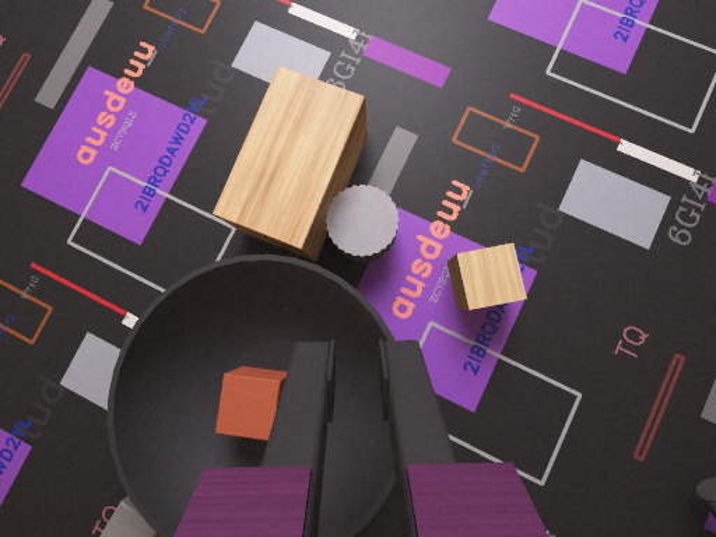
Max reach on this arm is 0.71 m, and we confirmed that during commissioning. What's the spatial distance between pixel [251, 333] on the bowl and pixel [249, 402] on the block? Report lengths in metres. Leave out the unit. 0.05
